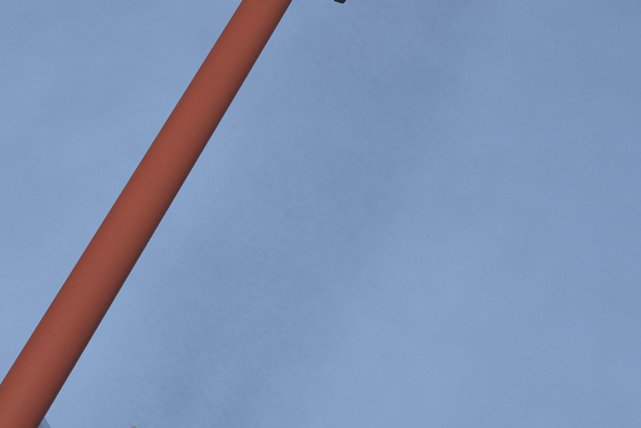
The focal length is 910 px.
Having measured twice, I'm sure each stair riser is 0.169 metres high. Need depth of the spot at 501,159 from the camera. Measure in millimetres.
475 mm
